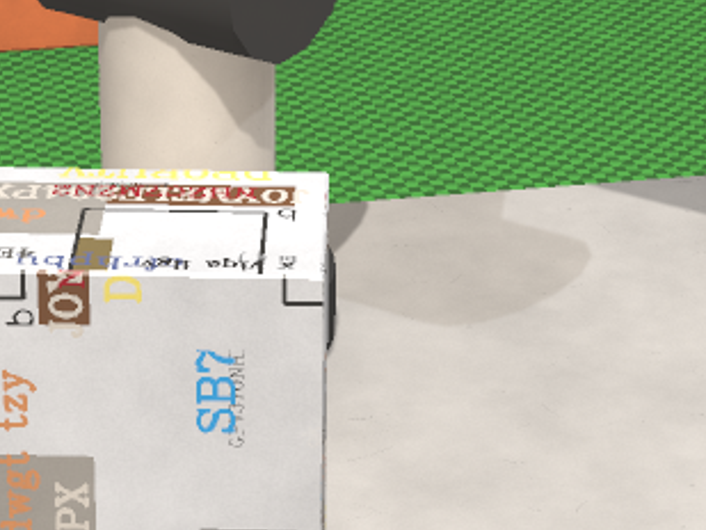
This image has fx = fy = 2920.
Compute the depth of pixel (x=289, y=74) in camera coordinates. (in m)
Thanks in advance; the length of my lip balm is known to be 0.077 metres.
About 3.441 metres
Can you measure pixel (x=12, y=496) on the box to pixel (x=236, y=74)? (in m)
About 0.318 metres
